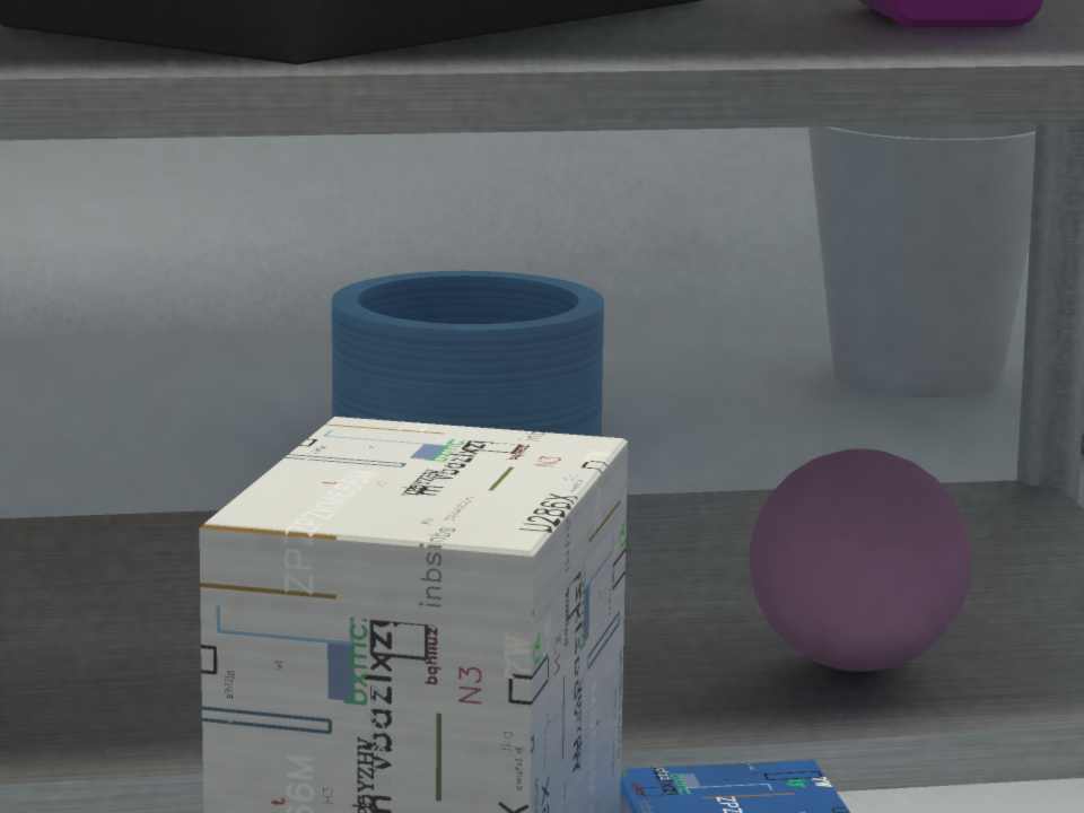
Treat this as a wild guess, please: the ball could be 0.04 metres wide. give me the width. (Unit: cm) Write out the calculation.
Distance from the camera ≈ 76.7 cm
Edges: (761, 609), (959, 510)
Size in the image = sqrt((959 - 761)^2 + (609 - 510)^2) = 221 px
Focal length ≈ 3040 px
Actual size = distance from the camera * size in the image / focal length = 76.7 * 221 / 3040 = 5.6 cm
